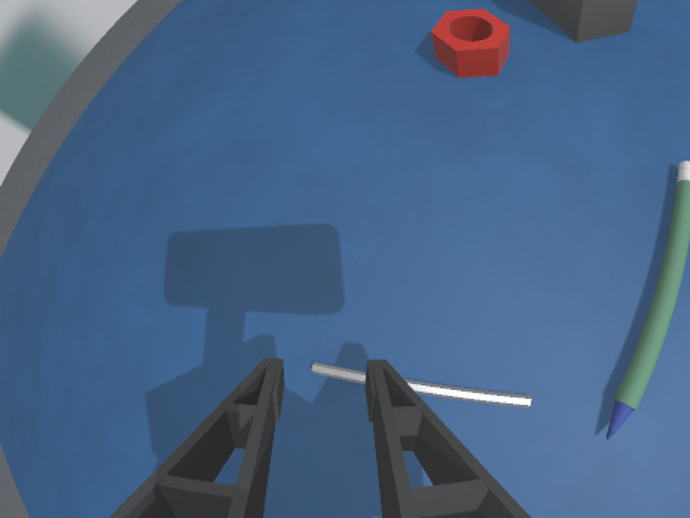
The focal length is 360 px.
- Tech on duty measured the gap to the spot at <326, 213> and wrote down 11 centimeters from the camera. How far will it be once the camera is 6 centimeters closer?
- 5 centimeters
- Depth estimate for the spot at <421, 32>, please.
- 12.4 centimeters
